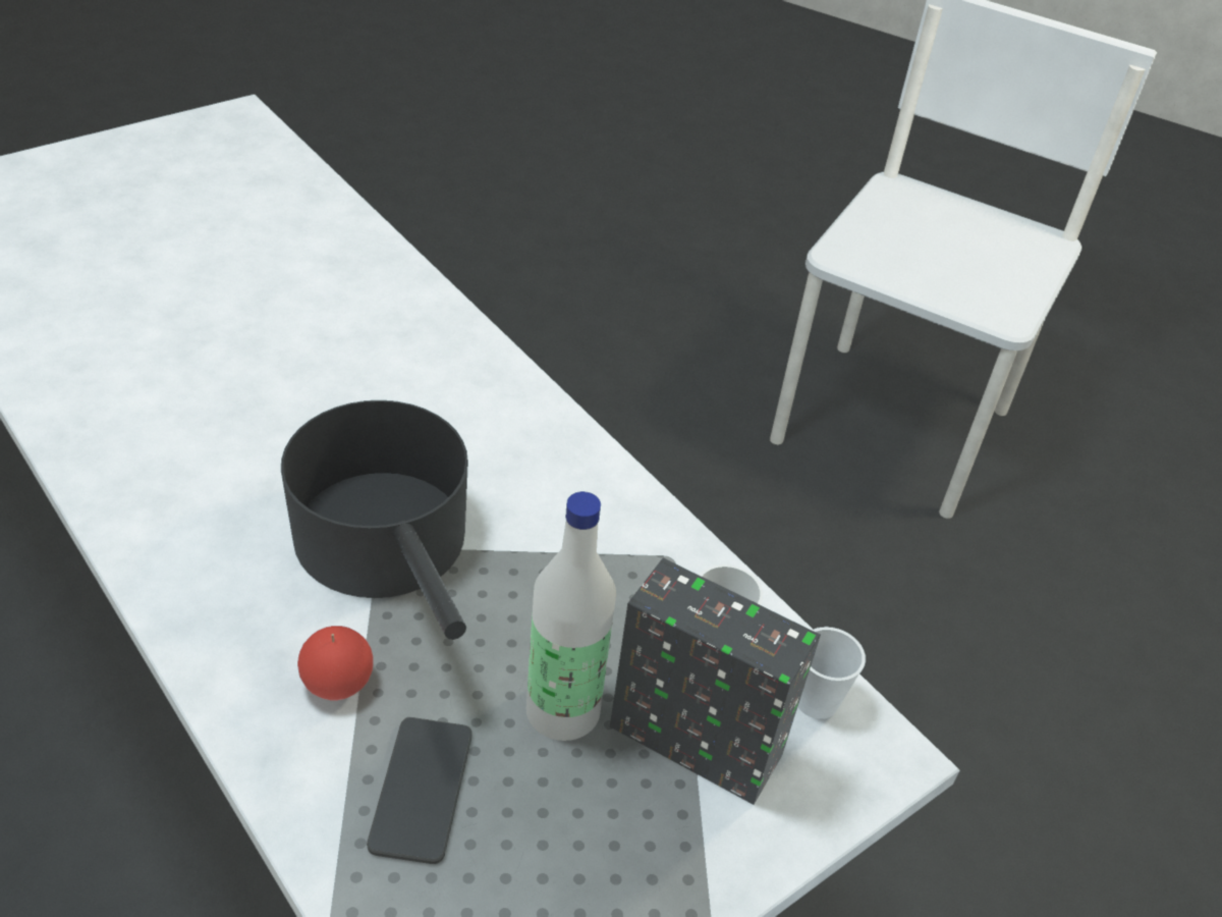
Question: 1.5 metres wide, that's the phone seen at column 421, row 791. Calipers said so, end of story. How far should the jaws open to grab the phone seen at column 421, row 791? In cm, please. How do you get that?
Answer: 1.5 metres can't be right, so I'll go by the picture.
Distance ≈ 119.5 cm
Edge pixels: (384, 781), (457, 798)
Apparent span = sqrt((457 - 384)^2 + (798 - 781)^2) = 75 px
Focal length ≈ 1260 px
Real span = distance * apparent span / focal length = 119.5 * 75 / 1260 = 7.1 cm
